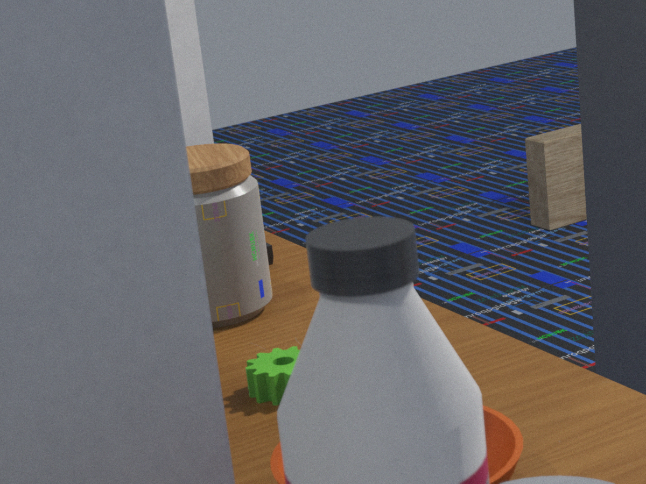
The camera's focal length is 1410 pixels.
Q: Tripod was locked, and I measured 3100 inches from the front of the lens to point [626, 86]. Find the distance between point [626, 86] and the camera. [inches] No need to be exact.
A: I think there's been a mix-up: it looks like 76 inches, not 3100 inches.
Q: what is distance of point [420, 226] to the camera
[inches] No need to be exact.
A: Maybe 154 inches.
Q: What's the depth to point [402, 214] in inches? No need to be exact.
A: Close to 160 inches.
